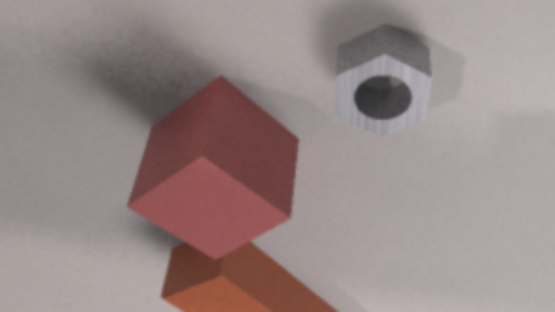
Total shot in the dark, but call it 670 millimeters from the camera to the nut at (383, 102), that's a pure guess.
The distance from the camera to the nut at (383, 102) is 192 millimeters.
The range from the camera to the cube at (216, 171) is 180 millimeters.
